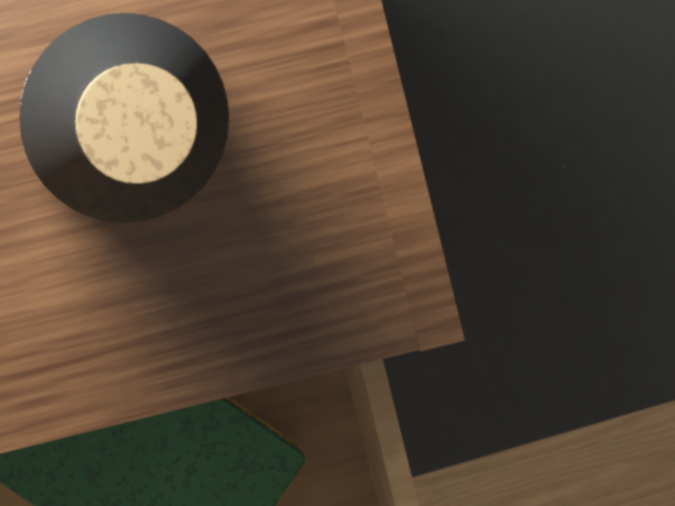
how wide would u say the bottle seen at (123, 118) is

59 millimetres

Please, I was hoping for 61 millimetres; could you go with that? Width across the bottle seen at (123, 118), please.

59 millimetres

